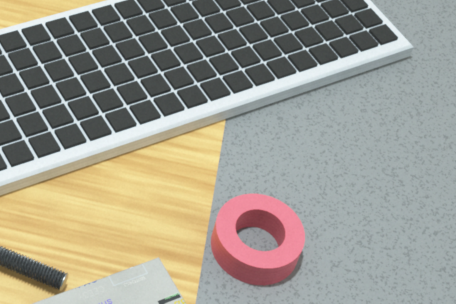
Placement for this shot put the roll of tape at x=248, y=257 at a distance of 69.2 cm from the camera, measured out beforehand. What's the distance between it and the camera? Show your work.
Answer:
Depth = 69.2 cm, as given
Answer: 69.2 cm
